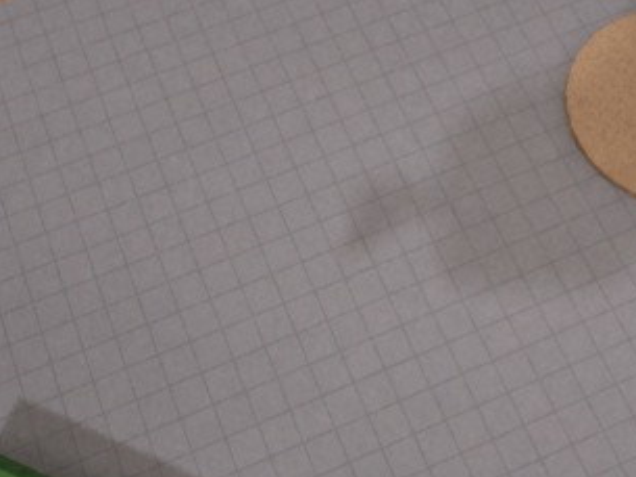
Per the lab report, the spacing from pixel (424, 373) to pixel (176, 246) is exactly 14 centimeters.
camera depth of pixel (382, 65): 38.1 centimeters
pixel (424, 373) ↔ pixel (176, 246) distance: 14 centimeters
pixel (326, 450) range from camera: 31.5 centimeters
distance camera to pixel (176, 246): 35 centimeters
